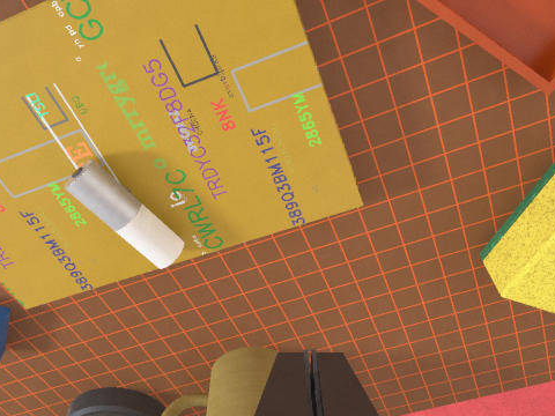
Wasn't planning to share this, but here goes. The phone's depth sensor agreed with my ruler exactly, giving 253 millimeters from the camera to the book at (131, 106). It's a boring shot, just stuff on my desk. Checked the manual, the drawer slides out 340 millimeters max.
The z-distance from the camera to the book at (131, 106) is 253 millimeters.
